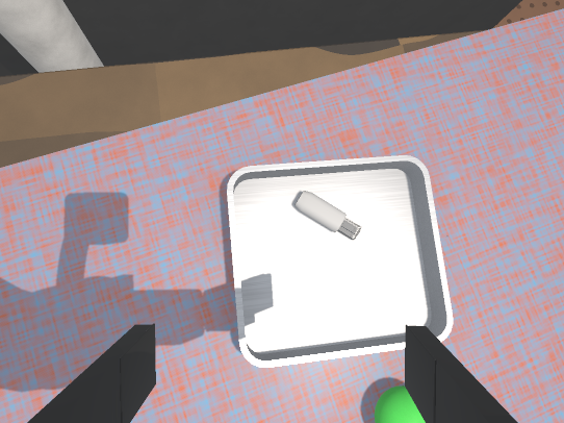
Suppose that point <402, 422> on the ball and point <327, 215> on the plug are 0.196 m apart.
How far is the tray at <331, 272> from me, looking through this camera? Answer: 0.417 m
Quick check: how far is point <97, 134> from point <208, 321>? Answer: 0.222 m
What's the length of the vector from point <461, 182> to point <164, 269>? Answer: 0.335 m
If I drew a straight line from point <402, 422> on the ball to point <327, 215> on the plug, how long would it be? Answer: 0.196 m
